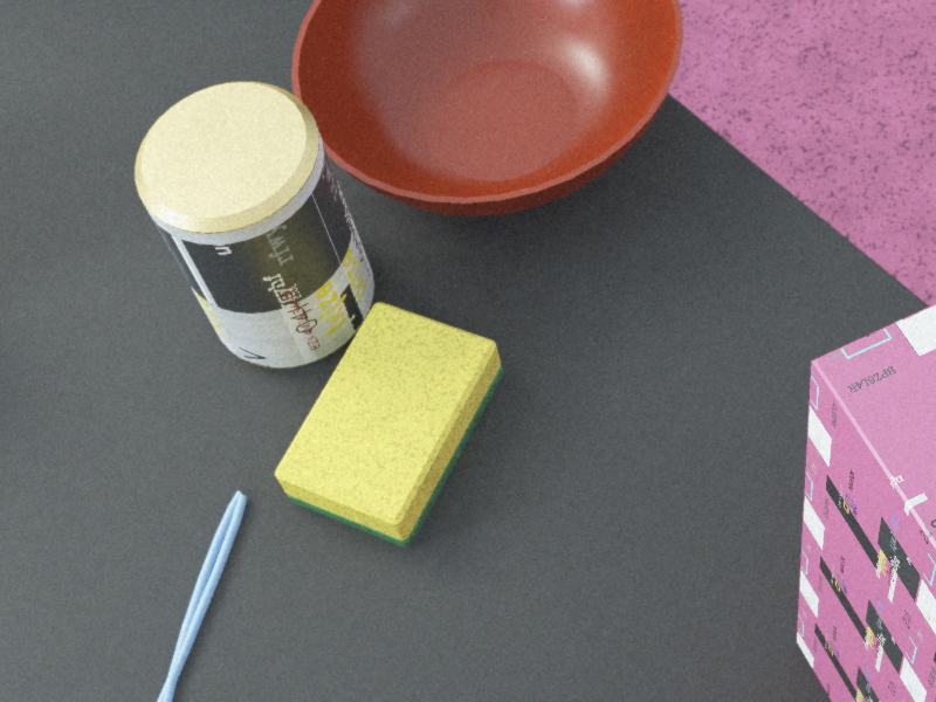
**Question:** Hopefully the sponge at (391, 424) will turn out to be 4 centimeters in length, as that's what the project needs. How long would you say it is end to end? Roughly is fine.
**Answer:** It comes to about 9 centimeters.

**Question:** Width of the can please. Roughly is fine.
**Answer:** Roughly 7 centimeters.

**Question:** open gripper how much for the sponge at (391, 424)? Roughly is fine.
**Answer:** 6 centimeters, roughly.

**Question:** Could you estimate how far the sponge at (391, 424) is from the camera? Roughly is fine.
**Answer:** 63 centimeters from the camera.

